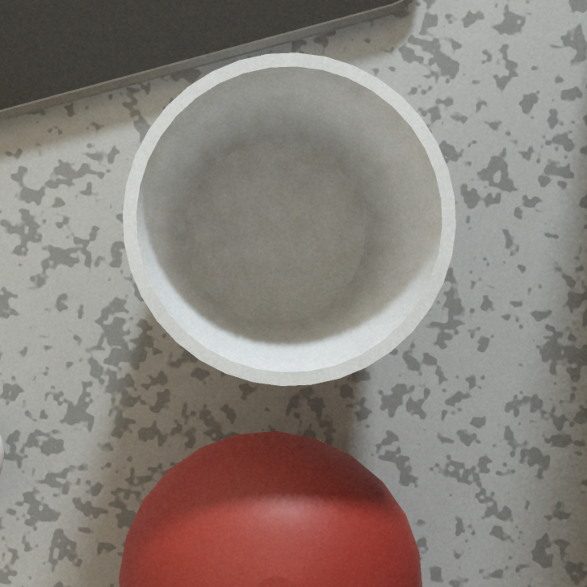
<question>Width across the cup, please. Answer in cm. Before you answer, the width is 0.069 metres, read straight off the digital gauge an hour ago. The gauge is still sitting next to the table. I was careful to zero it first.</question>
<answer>6.9</answer>
